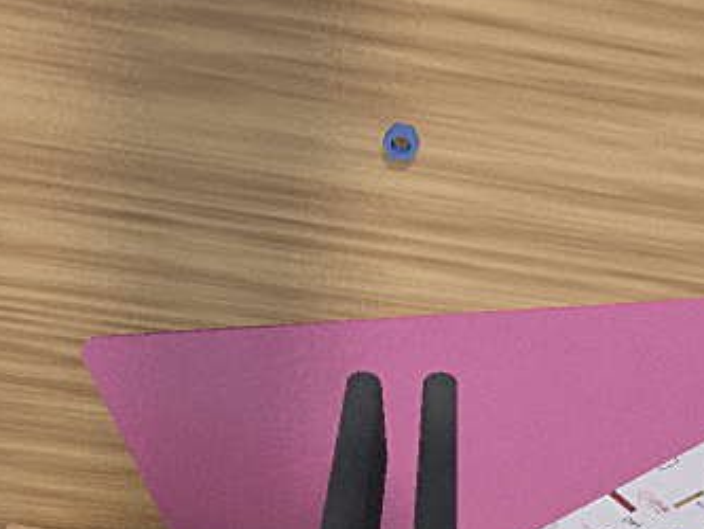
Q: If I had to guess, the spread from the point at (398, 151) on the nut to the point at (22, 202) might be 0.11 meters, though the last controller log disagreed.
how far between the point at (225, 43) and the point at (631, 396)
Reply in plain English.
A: About 0.19 meters apart.
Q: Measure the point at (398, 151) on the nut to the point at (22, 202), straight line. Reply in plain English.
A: About 0.125 meters apart.
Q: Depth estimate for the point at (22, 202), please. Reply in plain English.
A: Roughly 0.268 meters.
